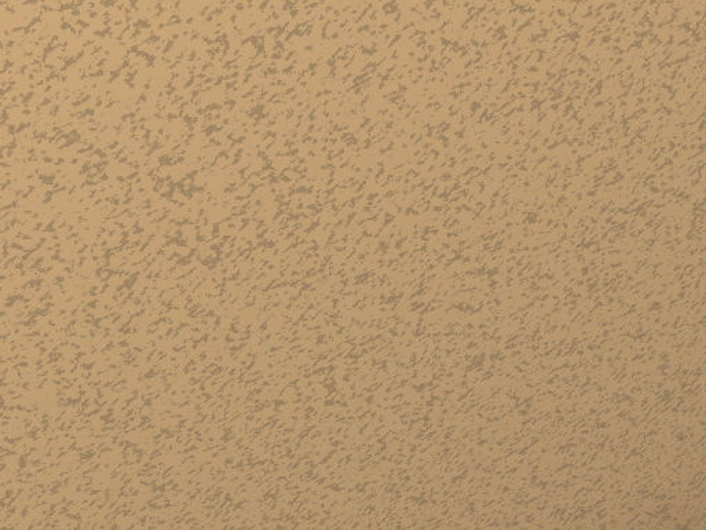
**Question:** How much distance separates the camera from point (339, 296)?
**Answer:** ~22.7 centimeters.

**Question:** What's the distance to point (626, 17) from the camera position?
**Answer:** ~21.7 centimeters.

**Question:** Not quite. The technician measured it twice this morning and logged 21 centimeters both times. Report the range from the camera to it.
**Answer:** 21 centimeters.

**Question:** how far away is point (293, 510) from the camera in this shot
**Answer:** ~24.6 centimeters.

